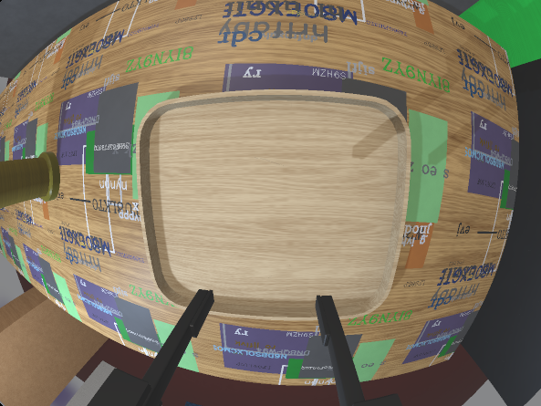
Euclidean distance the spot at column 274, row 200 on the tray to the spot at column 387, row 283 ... 162 mm.
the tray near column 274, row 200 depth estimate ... 212 mm.
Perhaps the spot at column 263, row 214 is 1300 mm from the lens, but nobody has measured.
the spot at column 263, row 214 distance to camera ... 216 mm.
